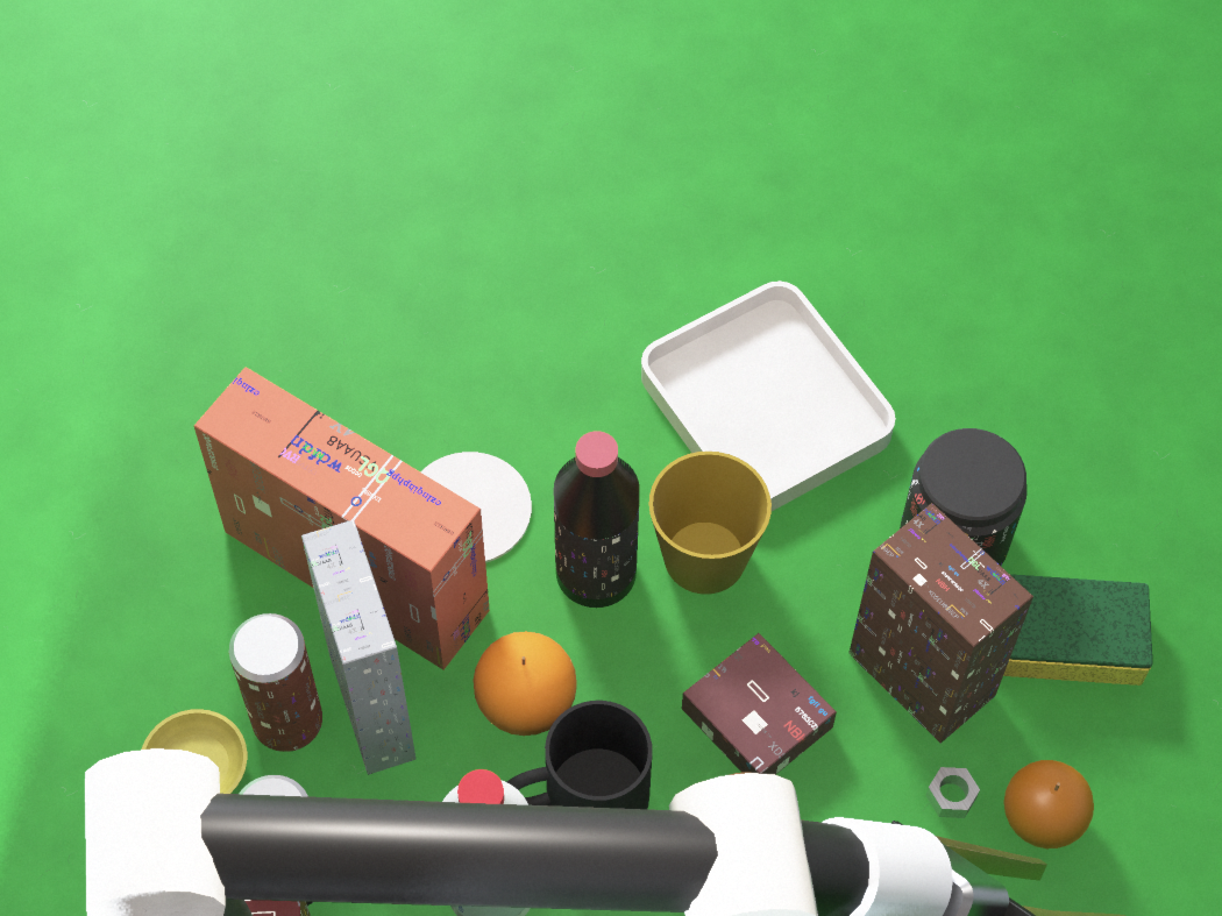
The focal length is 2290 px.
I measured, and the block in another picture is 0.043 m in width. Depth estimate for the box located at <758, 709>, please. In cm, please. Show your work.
Actual span ~ 8.9 cm
Edge pixels: (717, 666), (800, 754)
Span in pixels = sqrt((800 - 717)**2 + (754 - 666)**2) = 121 px
Distance = focal length * actual span / span in pixels = 2290 * 8.9 / 121 = 168.4 cm
